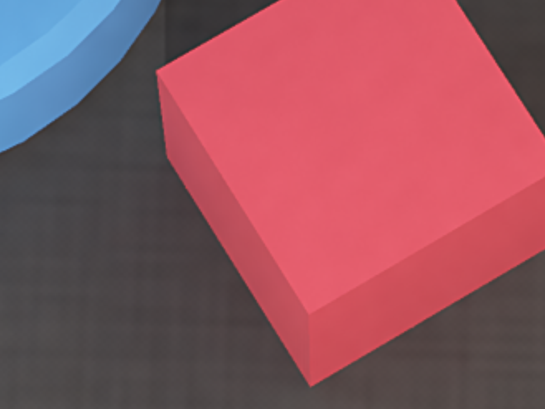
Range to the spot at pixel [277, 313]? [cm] 73.6 centimetres
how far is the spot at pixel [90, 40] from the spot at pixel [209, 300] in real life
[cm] 5.1 centimetres
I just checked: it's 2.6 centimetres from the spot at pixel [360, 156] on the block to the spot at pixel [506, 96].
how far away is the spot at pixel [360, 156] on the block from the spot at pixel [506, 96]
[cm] 2.6 centimetres
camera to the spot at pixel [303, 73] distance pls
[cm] 71.6 centimetres
